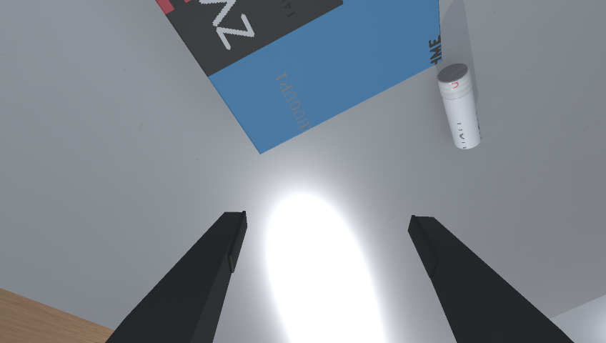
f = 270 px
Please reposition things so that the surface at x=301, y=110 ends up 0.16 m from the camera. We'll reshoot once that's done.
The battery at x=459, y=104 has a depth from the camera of 0.18 m.
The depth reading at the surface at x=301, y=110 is 0.13 m.
